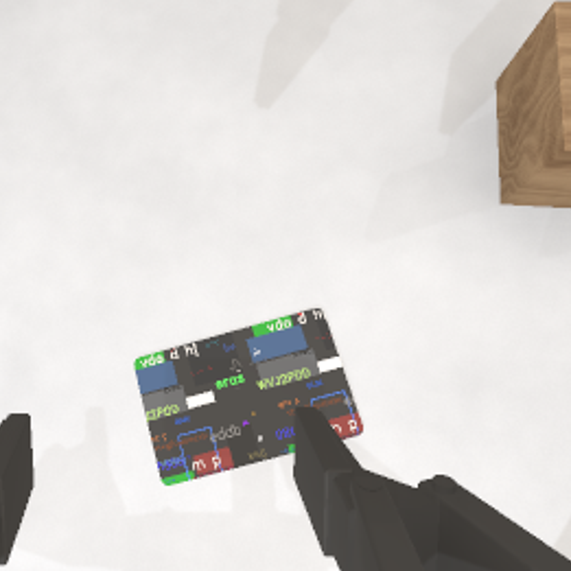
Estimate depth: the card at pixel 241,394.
26.3 cm
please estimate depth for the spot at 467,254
28 cm
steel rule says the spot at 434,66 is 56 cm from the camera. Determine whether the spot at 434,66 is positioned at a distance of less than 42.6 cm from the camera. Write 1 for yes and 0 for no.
0
